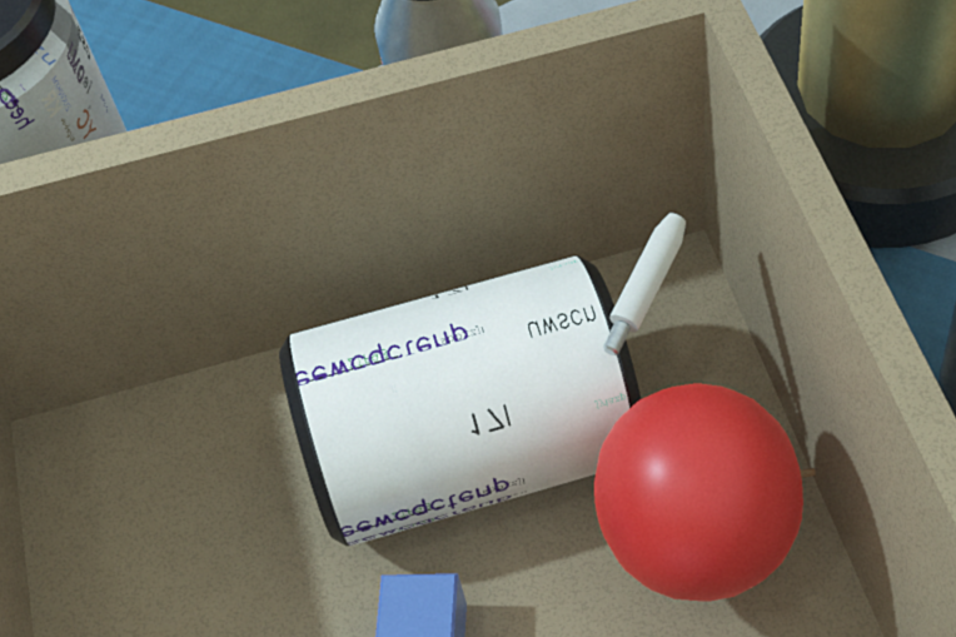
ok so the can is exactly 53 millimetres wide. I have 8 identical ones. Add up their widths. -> 424 millimetres
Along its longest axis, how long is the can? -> Approximately 81 millimetres
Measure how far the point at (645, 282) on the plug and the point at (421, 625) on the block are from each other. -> Approximately 98 millimetres
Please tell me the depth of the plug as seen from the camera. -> Approximately 380 millimetres
